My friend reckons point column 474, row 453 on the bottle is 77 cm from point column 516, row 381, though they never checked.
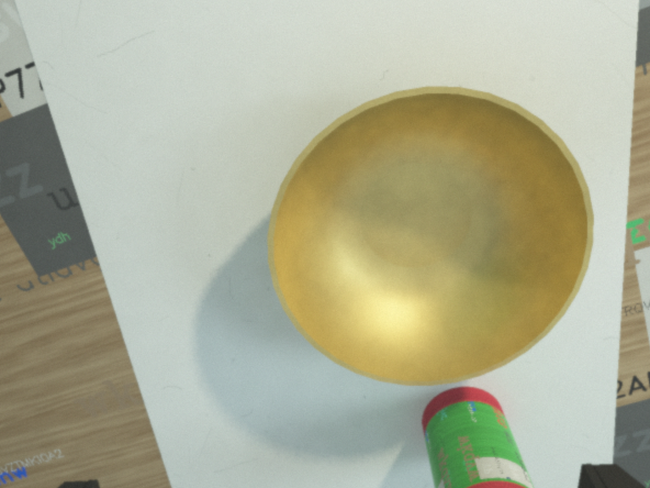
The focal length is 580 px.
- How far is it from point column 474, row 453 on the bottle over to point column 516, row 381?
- 7.1 cm
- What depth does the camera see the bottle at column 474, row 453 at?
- 31.9 cm
